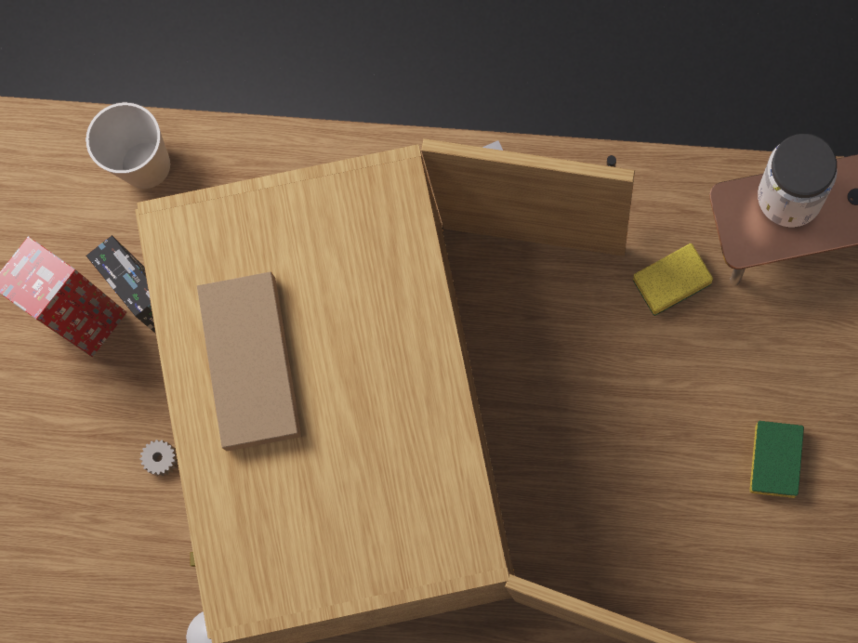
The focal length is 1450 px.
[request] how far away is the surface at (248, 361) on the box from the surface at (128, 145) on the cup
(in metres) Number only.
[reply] 0.52
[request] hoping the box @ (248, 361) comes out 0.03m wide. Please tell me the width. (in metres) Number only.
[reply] 0.08
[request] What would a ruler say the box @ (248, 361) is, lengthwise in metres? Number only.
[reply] 0.18
